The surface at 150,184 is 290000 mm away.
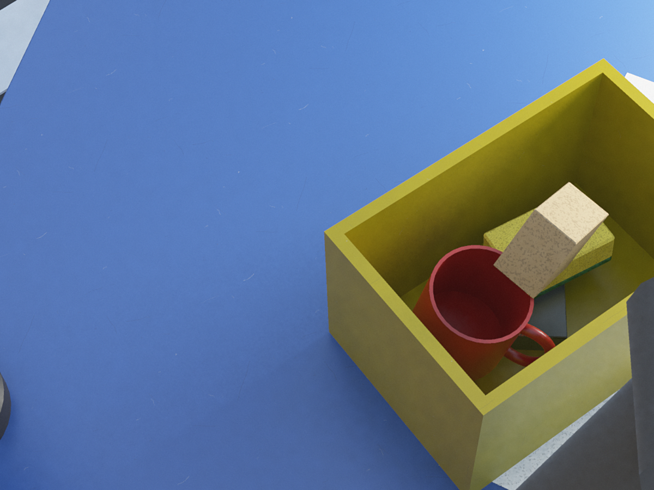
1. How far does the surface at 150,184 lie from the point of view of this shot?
About 1267 mm, going by the photo. Is 290000 mm a typo?
